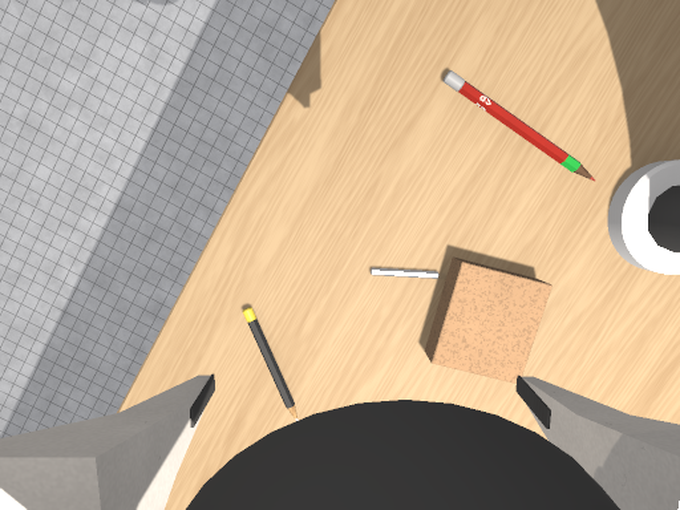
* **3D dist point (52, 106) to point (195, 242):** 497 mm
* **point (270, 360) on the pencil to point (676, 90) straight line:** 389 mm
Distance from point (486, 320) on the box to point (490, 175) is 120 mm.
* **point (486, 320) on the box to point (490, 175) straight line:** 120 mm
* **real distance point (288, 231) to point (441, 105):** 163 mm
